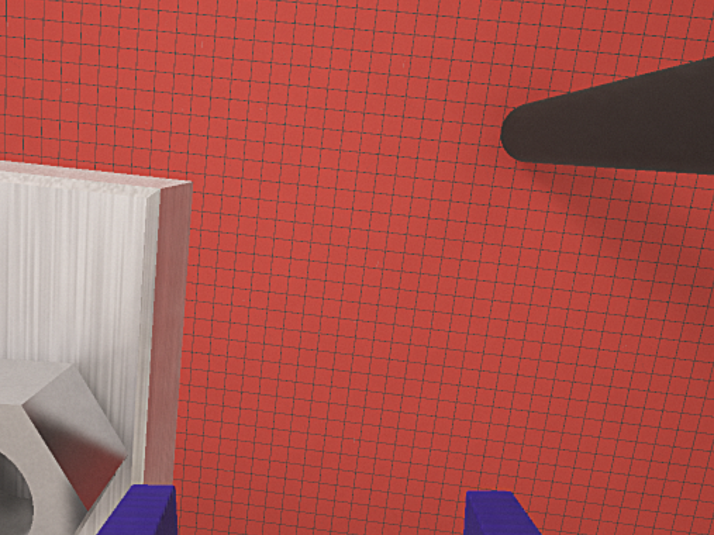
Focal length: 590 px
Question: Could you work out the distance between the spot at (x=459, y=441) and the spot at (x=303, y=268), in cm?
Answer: Approximately 40.2 cm.

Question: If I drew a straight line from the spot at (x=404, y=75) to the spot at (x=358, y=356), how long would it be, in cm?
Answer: Approximately 46 cm.

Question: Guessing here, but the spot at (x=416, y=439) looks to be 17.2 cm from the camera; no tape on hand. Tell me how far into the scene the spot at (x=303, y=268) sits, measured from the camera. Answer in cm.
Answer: Approximately 96.8 cm.

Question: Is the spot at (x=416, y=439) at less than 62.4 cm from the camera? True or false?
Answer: False.

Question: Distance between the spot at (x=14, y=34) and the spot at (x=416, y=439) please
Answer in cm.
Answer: Approximately 93.7 cm.

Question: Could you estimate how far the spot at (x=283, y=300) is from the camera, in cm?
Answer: Approximately 97.8 cm.

